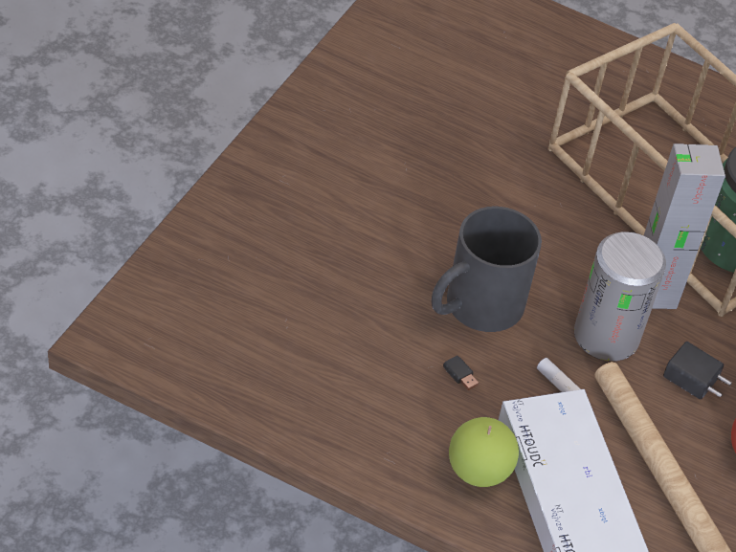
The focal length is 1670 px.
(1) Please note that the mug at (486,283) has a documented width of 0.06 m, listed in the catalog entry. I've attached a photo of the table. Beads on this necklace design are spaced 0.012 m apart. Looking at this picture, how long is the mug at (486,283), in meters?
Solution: It's 0.09 m long.
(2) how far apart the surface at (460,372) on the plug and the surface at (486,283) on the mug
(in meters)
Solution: I get 0.07 m.
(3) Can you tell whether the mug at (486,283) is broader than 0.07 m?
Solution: no
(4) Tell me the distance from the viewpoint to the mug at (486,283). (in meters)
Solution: 1.22 m.
